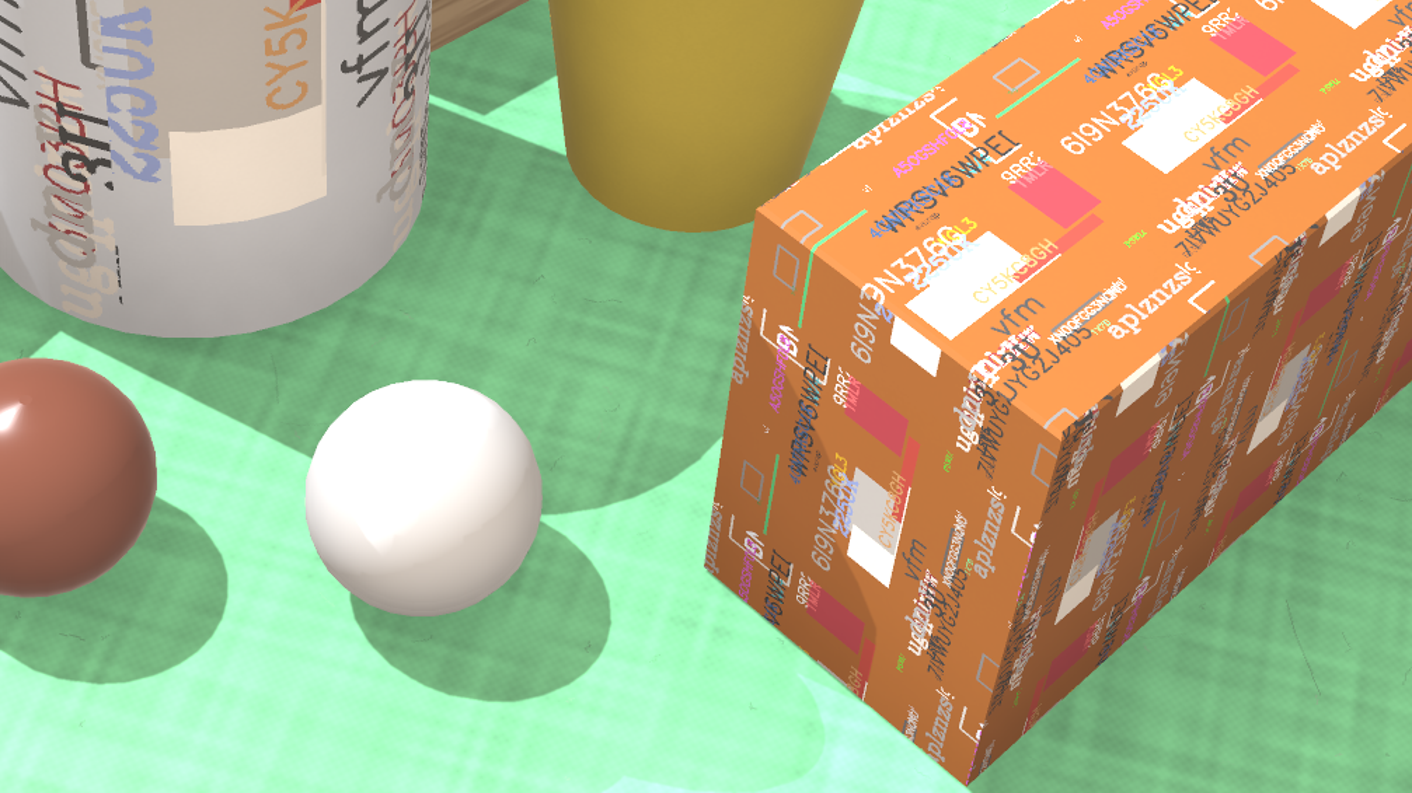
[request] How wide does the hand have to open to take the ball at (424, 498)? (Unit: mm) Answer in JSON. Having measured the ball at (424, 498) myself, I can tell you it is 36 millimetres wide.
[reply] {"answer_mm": 36}
